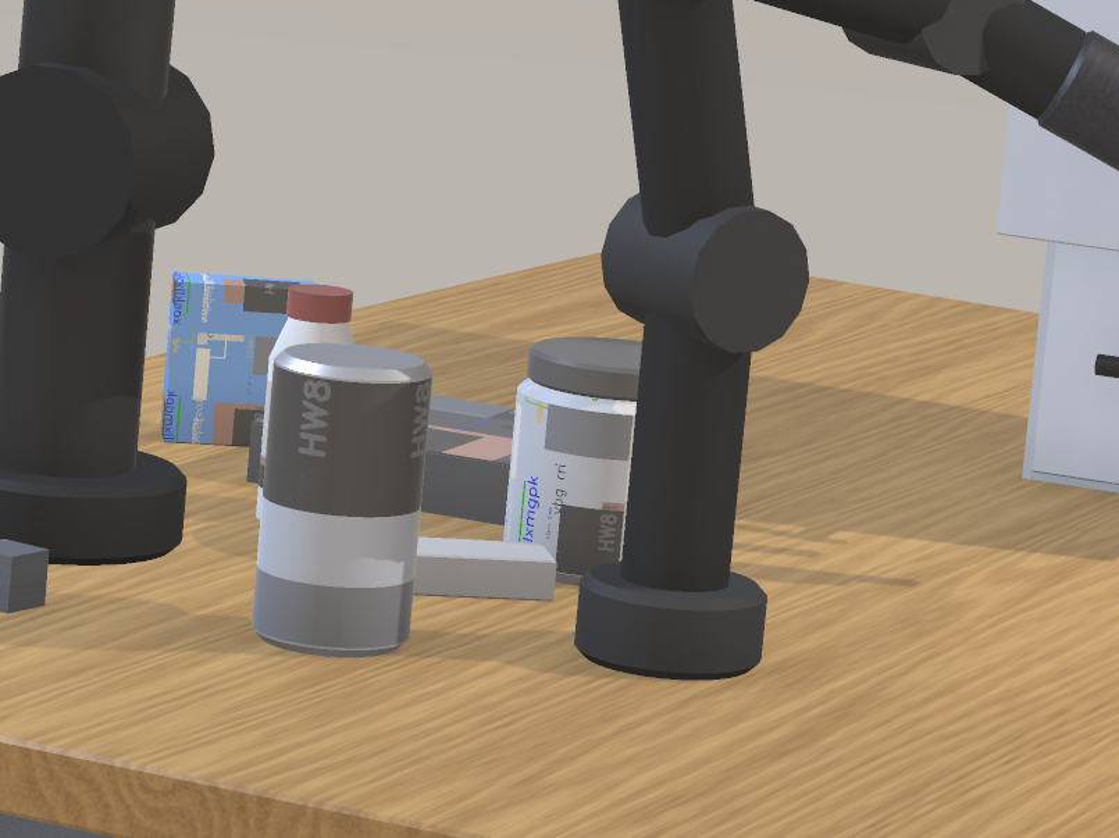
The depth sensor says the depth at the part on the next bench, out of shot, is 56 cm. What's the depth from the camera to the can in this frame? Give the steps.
Actual size ~ 12.9 cm
Opposite edges: (328, 655), (355, 344)
Size in pixels = sqrt((355 - 328)**2 + (655 - 344)**2) = 312 px
Focal length ~ 5130 px
Depth = focal length * actual size / size in pixels = 5130 * 12.9 / 312 = 212.1 cm
